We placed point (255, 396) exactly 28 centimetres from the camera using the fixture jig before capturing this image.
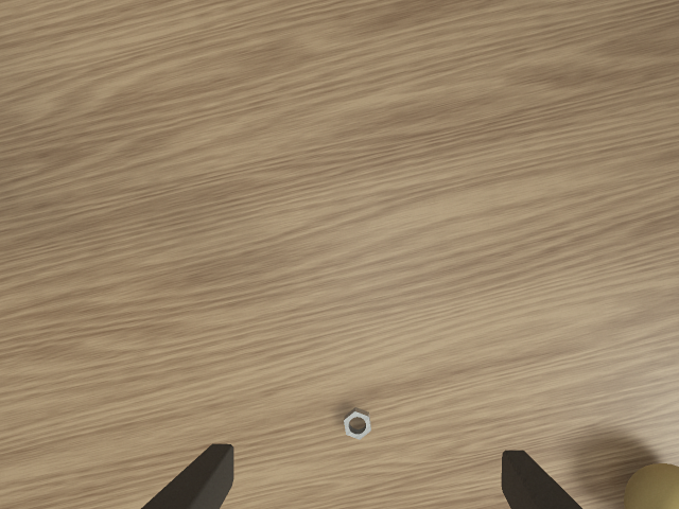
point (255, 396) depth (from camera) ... 28 centimetres
